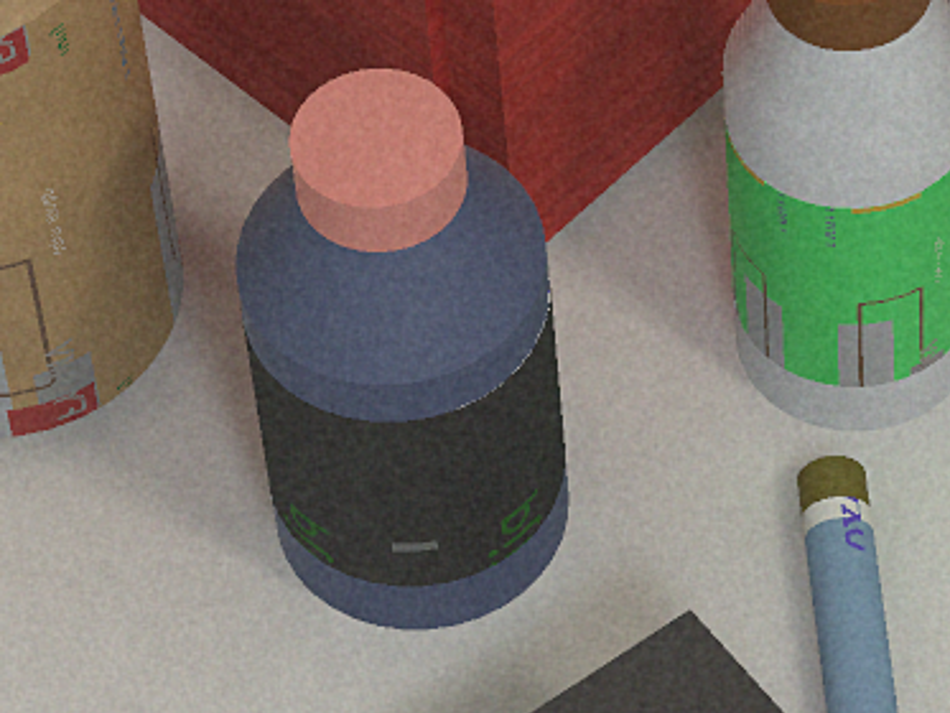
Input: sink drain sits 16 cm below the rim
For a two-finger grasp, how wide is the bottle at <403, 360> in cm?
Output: The physical width of the bottle at <403, 360> comes out to 5.4 centimetres.
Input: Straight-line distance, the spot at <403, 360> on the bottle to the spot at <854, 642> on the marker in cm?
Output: The Euclidean distance from the spot at <403, 360> on the bottle to the spot at <854, 642> on the marker measures 10.6 centimetres.
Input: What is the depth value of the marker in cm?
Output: Measured from the camera, the marker is 117.1 centimetres away.
